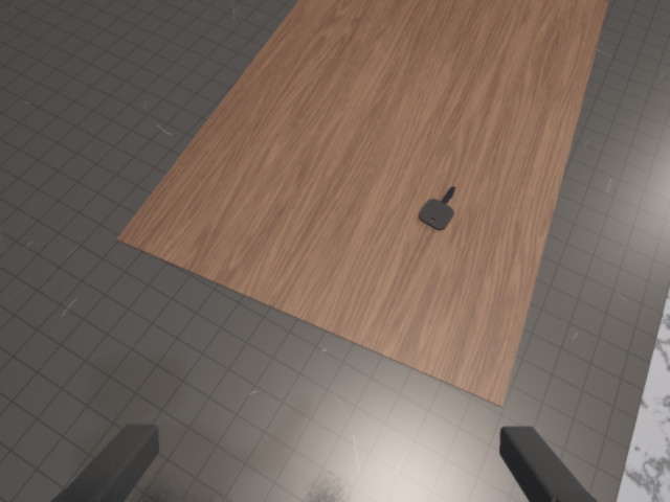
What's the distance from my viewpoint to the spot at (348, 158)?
Maybe 0.48 m.
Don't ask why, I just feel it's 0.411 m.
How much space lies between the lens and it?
0.48 m or so.
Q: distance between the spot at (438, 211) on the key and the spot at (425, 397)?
Looks like 0.17 m.
